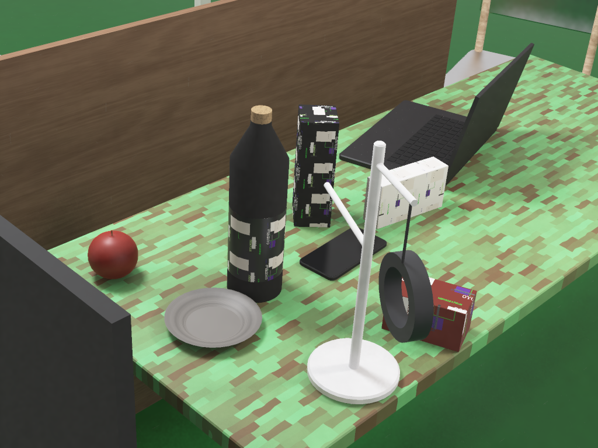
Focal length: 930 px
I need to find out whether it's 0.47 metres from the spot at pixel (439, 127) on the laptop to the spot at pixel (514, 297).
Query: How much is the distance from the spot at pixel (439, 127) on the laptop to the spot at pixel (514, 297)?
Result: approximately 0.6 metres
